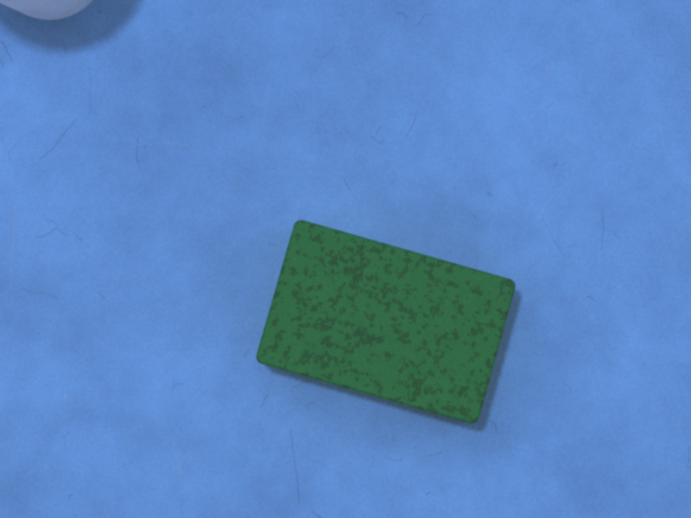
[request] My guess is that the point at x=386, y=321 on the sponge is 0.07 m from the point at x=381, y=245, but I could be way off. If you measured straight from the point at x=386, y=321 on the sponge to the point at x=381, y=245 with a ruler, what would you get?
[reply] Roughly 0.034 m.
